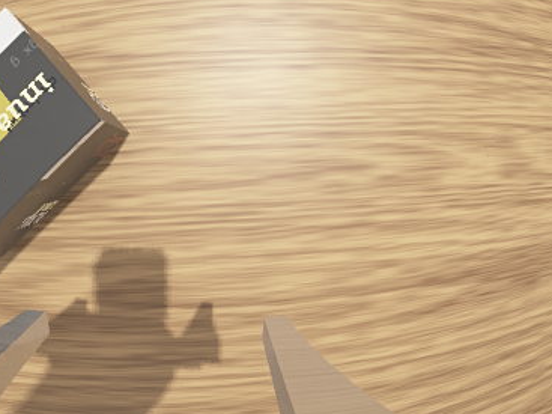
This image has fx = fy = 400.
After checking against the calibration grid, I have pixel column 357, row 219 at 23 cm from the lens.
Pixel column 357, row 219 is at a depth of 23 cm.
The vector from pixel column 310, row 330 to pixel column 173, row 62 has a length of 17.3 cm.
